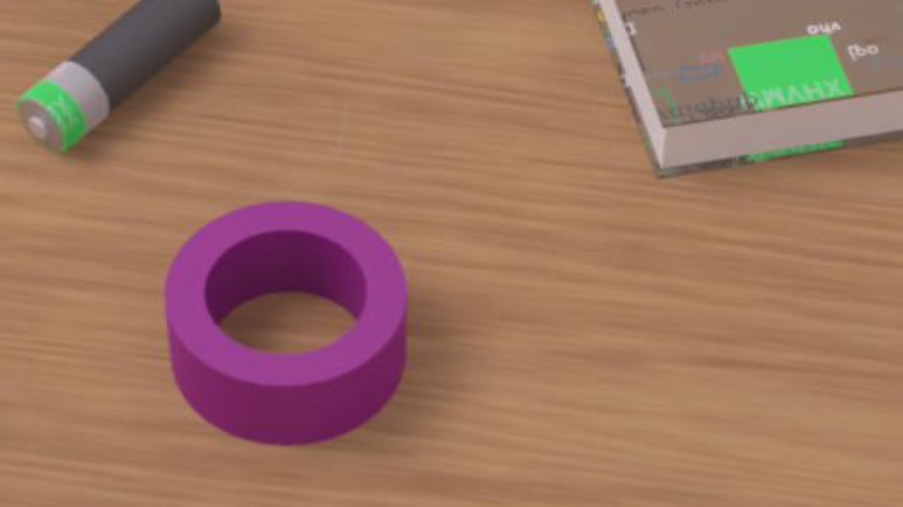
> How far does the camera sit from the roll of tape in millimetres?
570 mm
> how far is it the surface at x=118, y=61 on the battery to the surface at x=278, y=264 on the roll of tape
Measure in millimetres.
63 mm
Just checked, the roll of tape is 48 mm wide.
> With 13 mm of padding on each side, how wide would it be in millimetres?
74 mm
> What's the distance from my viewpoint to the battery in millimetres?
617 mm
